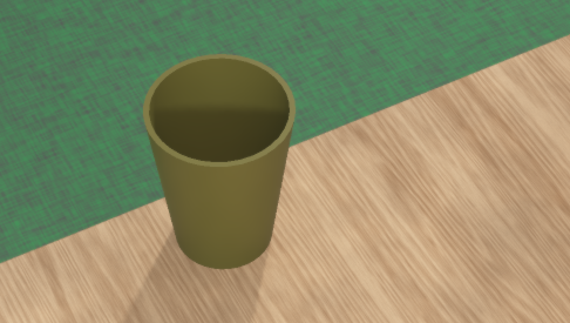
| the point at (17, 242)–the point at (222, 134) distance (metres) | 1.107 |
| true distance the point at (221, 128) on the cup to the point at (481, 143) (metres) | 0.16 |
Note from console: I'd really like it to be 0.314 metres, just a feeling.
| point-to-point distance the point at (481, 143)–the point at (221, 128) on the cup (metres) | 0.16 |
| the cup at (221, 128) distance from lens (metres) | 0.833 |
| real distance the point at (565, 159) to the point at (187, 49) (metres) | 1.268 |
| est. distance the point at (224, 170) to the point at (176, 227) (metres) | 0.079 |
